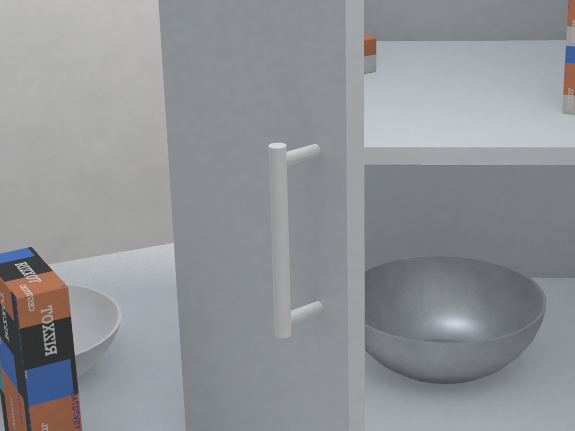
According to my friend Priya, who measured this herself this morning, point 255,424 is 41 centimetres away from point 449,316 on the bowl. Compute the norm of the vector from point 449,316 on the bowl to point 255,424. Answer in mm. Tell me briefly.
That's given as 410 millimeters.
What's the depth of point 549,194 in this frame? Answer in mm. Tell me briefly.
1663 millimeters.
